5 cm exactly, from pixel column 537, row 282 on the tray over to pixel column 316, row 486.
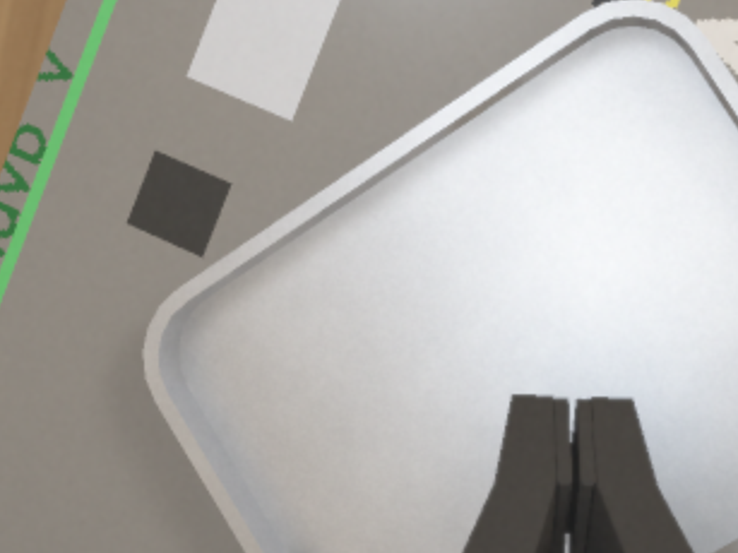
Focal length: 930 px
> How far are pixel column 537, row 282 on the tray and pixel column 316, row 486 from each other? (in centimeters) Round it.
5 cm
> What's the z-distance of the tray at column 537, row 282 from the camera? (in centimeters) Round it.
roughly 15 cm
